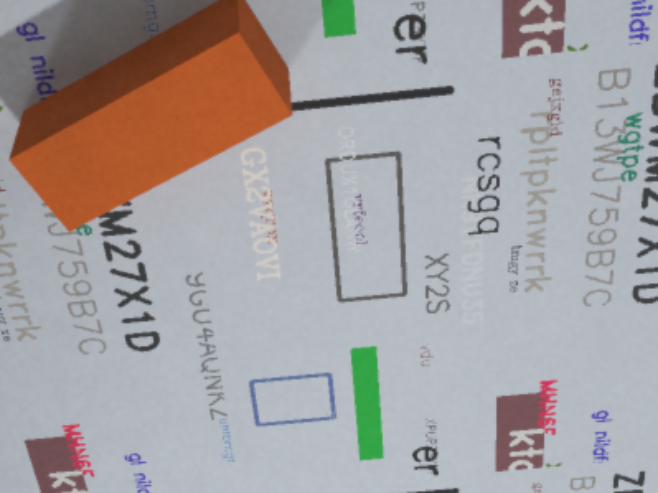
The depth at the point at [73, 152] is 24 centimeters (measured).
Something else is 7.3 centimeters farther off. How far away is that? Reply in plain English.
That would be 31.3 centimeters.

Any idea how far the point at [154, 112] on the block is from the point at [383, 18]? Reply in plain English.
Straight line: 5.3 centimeters.

